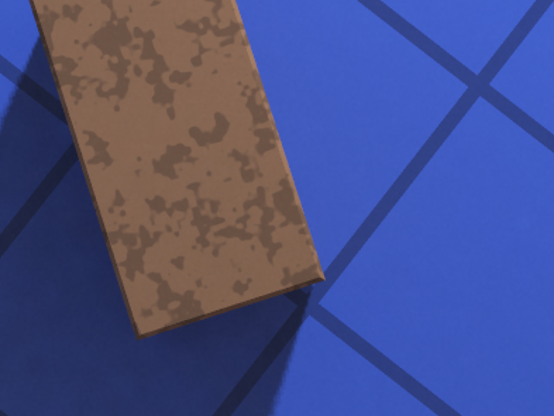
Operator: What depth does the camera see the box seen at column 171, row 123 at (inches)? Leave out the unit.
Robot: 13.3
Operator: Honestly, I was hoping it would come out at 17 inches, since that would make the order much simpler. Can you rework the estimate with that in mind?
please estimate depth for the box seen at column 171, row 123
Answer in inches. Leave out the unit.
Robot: 13.3
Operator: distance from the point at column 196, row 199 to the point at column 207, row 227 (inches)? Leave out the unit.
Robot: 0.2
